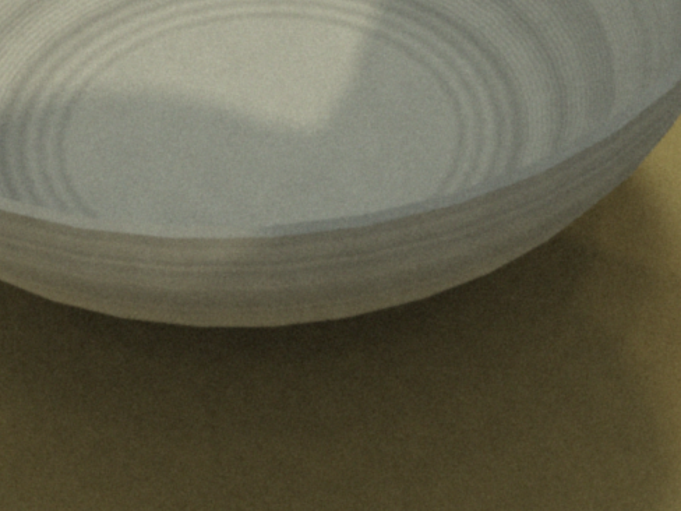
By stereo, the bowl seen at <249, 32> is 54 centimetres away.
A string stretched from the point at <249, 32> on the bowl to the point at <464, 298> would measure 7 centimetres.
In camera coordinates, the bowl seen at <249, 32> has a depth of 54 centimetres.
